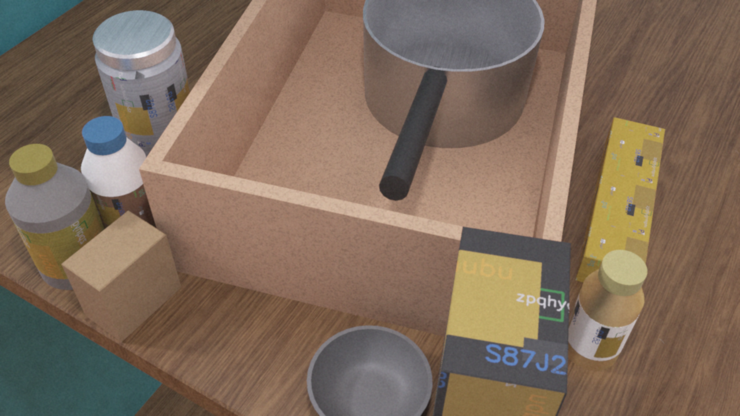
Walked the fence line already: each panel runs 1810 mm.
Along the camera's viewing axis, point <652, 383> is 1480 mm out.
